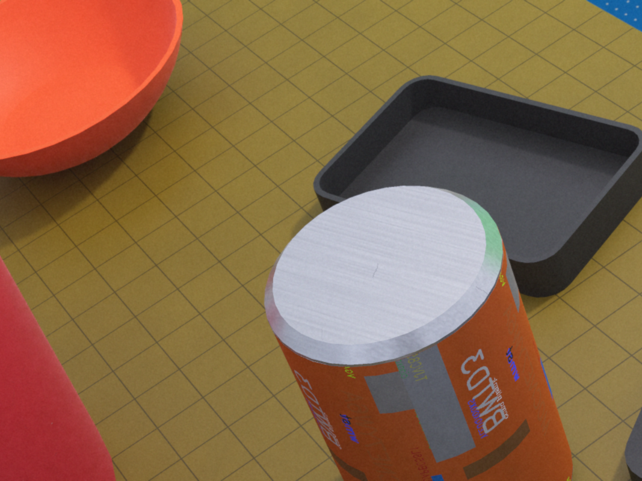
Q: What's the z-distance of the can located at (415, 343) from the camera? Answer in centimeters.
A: about 46.5 cm
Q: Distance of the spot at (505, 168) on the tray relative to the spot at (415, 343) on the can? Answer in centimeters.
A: about 21.8 cm
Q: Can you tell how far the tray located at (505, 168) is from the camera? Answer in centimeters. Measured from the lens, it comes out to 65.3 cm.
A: 65.3 cm
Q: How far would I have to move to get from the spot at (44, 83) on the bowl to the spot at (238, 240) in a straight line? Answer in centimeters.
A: about 17.7 cm
